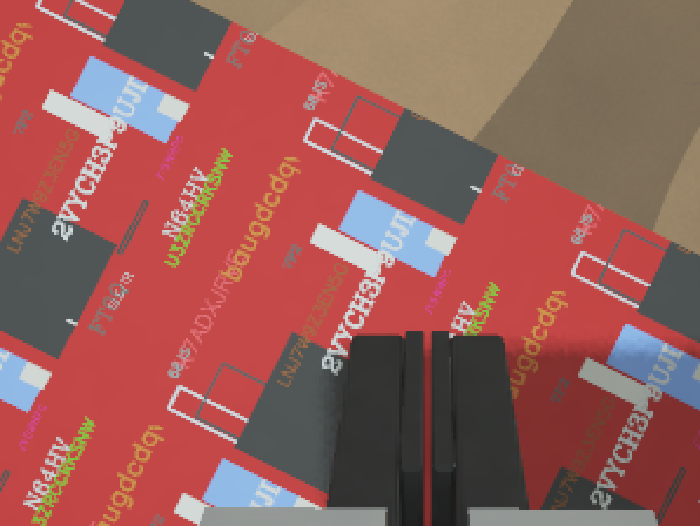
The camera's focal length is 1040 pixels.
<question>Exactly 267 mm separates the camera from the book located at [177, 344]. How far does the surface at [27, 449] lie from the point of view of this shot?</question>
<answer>That's 266 mm.</answer>
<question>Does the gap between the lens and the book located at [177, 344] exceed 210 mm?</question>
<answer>Yes</answer>
